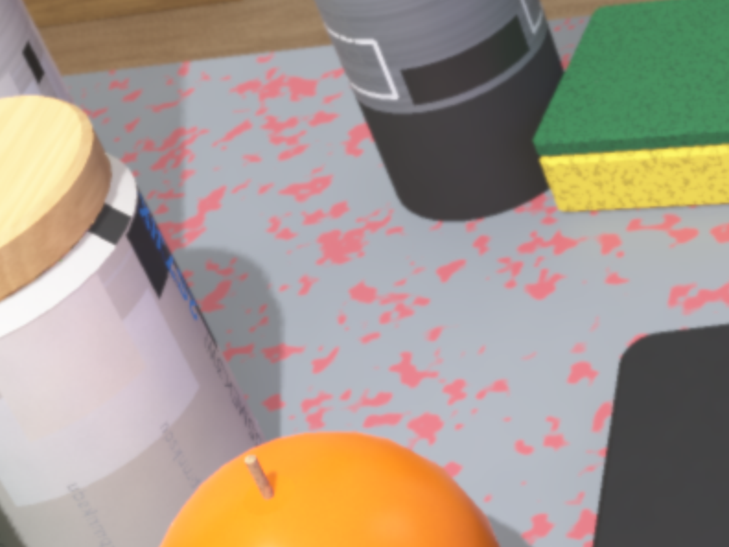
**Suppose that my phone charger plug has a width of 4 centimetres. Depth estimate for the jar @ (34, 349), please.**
42 centimetres.

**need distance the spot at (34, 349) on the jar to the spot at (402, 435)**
11 centimetres.

